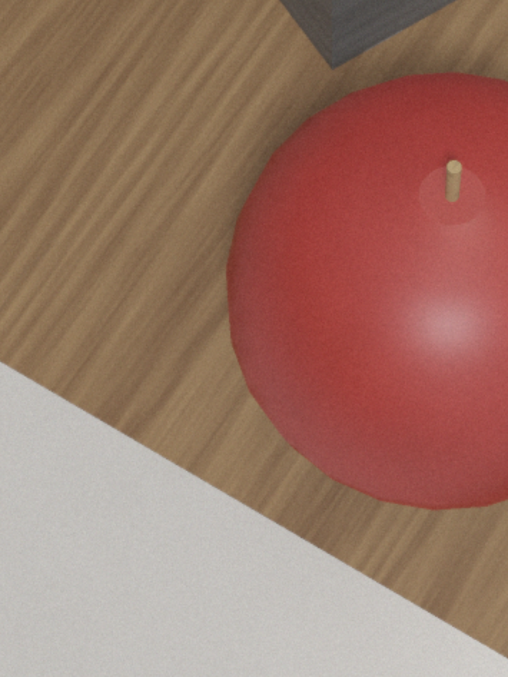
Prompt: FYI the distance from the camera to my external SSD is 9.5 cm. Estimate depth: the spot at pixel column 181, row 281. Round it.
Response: 53 cm

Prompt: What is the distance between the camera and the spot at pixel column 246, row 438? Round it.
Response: 51 cm

